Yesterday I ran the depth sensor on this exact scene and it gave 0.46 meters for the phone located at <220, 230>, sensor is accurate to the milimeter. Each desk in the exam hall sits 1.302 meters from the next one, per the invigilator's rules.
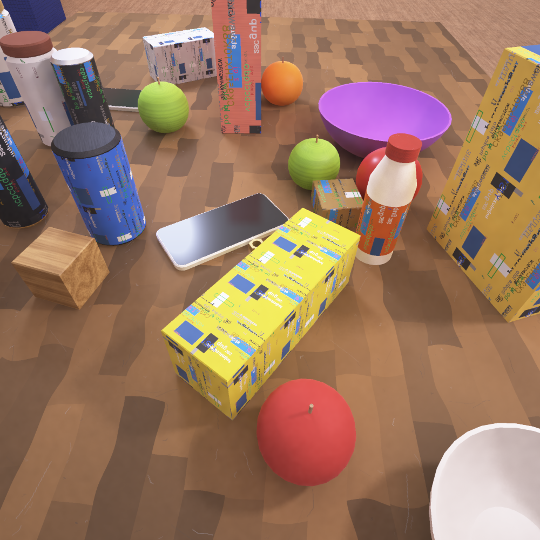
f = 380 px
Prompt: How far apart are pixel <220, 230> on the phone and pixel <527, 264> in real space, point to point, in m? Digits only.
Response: 0.32

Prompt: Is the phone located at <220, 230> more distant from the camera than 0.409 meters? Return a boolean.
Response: True

